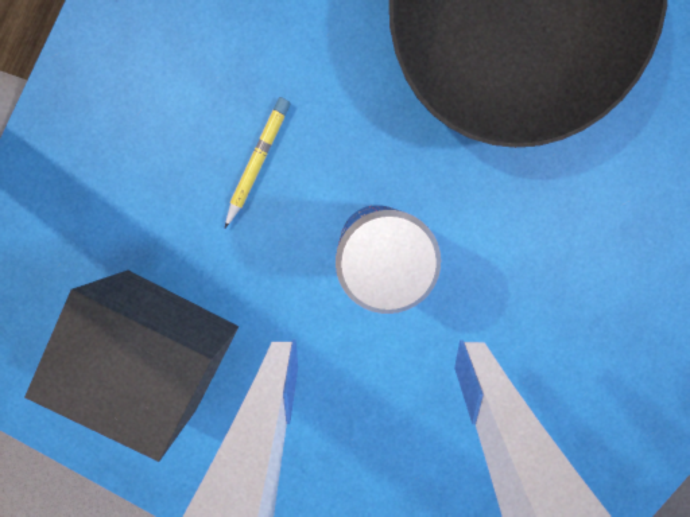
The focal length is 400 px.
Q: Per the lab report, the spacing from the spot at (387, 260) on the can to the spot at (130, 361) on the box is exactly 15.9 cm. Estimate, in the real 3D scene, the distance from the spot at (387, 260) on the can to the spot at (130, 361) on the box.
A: 15.9 cm
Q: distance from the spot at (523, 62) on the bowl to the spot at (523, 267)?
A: 13.1 cm
